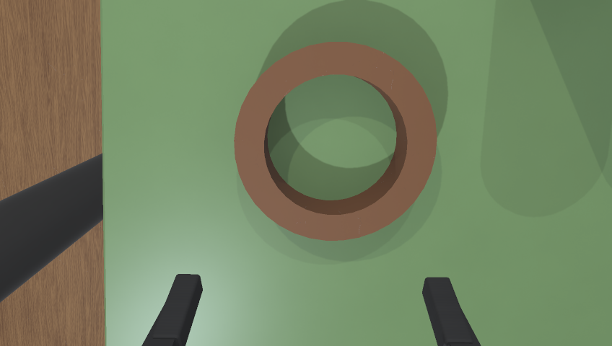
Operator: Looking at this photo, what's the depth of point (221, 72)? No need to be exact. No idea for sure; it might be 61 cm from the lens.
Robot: Around 22 cm
